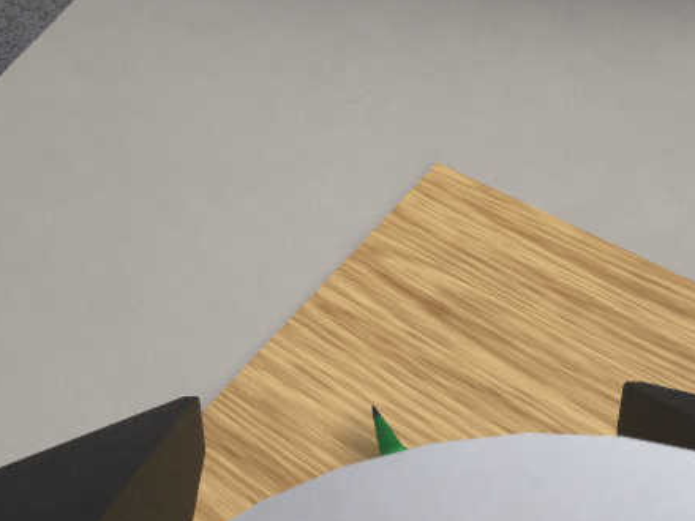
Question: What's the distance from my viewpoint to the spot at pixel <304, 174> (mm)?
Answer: 325 mm.

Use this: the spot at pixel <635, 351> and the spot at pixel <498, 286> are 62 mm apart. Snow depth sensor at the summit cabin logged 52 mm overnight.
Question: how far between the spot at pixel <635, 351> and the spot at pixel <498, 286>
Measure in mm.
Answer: 62 mm.

